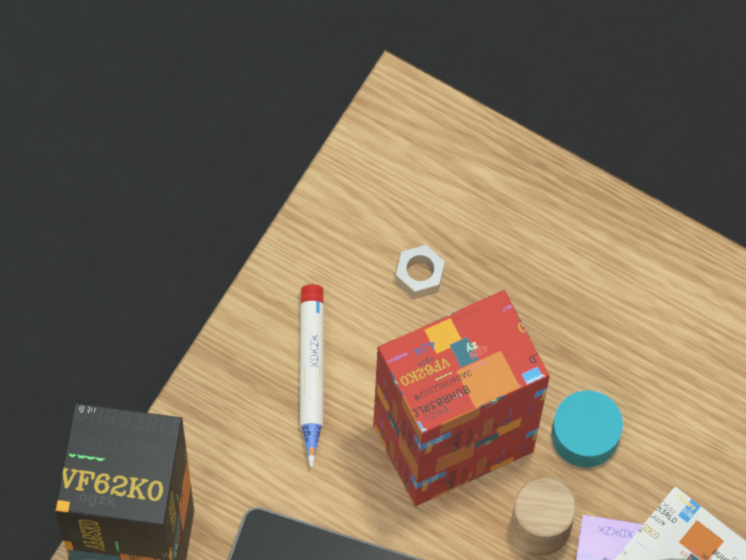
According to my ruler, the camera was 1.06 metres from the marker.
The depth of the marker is 1.06 metres.
